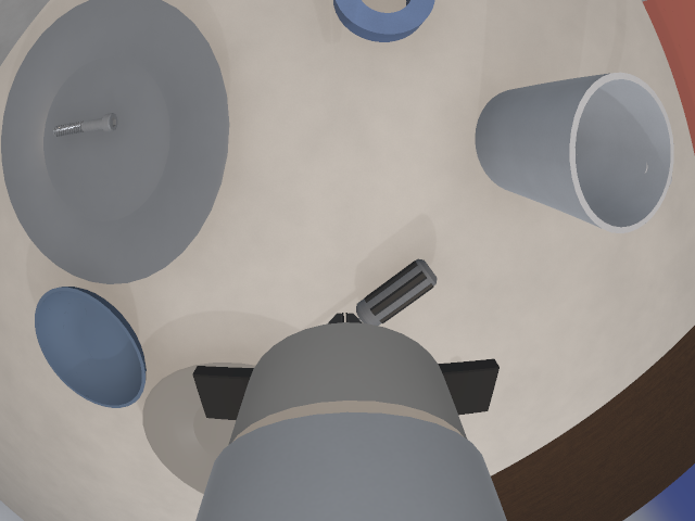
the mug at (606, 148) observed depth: 16.6 cm
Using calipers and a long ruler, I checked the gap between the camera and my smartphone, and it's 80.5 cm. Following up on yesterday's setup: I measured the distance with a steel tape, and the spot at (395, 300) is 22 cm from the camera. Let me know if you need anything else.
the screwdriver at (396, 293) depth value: 21.9 cm
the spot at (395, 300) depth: 22 cm
